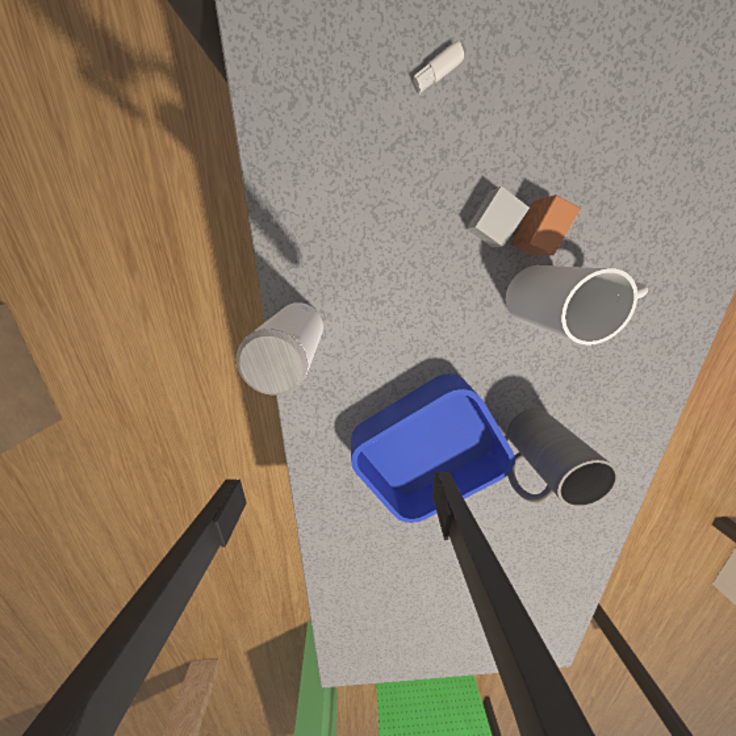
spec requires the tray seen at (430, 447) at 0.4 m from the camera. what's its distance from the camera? around 0.408 m
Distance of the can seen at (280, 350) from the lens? around 0.208 m
